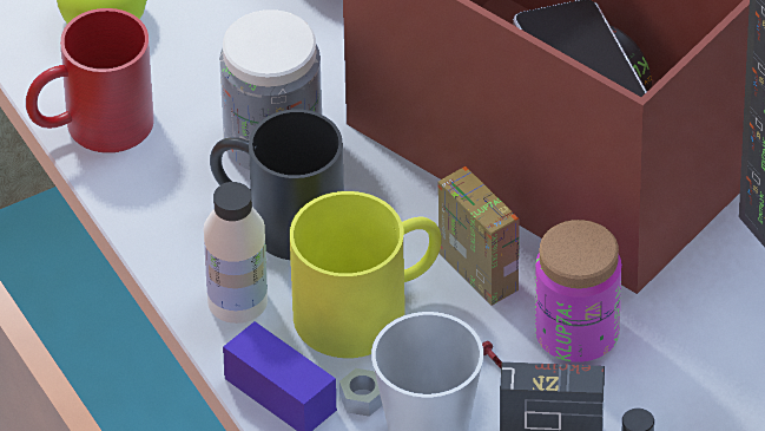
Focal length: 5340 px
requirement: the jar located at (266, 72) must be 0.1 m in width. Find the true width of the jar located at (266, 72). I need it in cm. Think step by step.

Depth ≈ 429.5 cm
Edge pixels: (221, 76), (320, 71)
Size in the image = √((320 - 221)² + (76 - 71)²) = 99 px
True size = depth × size in the image / focal length = 429.5 × 99 / 5340 = 8.0 cm
